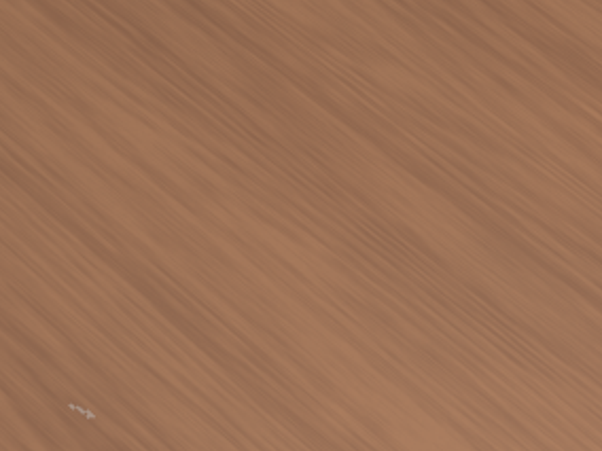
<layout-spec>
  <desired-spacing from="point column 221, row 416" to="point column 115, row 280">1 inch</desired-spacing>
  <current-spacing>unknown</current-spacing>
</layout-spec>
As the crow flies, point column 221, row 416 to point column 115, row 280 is 1.3 inches.
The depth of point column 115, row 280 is 9.1 inches.
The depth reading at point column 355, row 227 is 9.8 inches.
